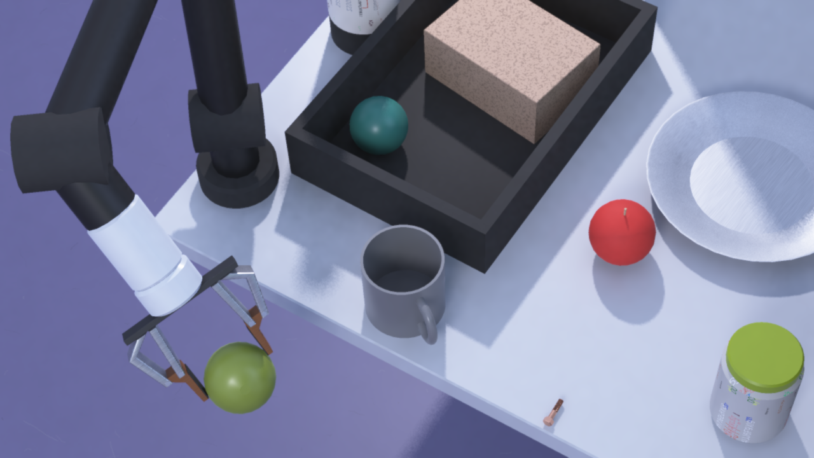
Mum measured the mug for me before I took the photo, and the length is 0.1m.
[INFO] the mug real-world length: 0.1m
